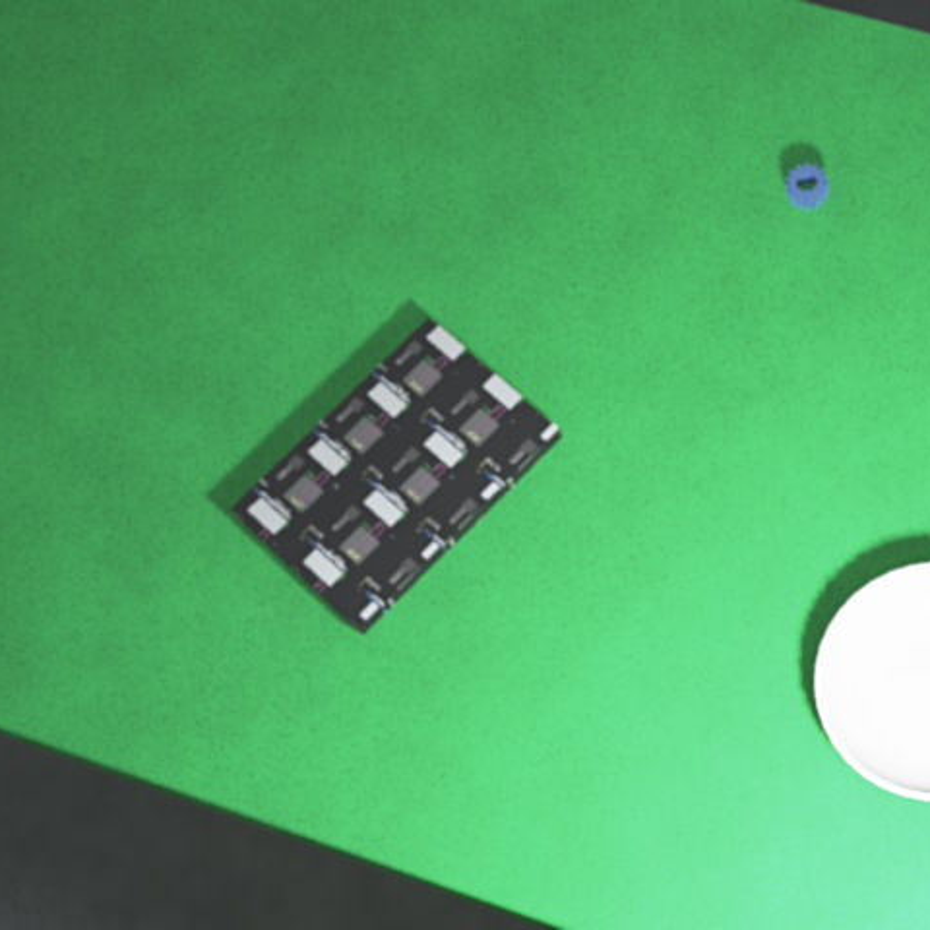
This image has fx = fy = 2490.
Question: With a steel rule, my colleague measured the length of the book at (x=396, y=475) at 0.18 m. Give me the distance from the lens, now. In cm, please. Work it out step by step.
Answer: Physical size = 18.0 cm (from the question)
Endpoints: (296, 573), (495, 374)
Size in the image = √((495 - 296)² + (573 - 374)²) = 281 px
Distance from the camera = focal length × physical size / size in the image = 2490 × 18.0 / 281 = 159.5 cm
